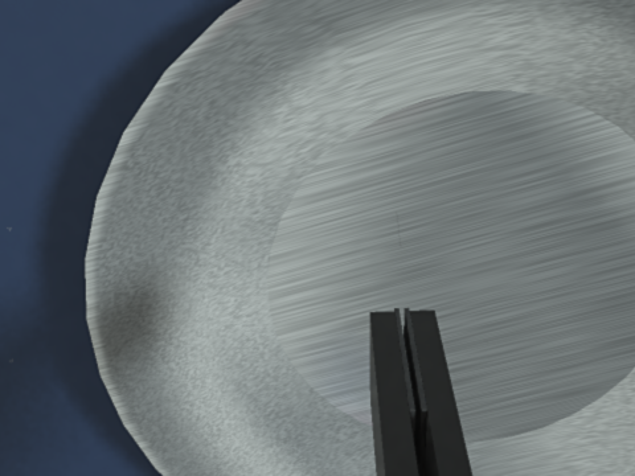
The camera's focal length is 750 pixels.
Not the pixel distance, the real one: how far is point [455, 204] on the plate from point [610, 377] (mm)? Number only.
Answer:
76
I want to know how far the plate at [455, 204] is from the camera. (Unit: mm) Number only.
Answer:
192
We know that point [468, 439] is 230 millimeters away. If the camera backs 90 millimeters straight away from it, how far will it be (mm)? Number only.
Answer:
320
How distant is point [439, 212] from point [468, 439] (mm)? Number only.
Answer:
81
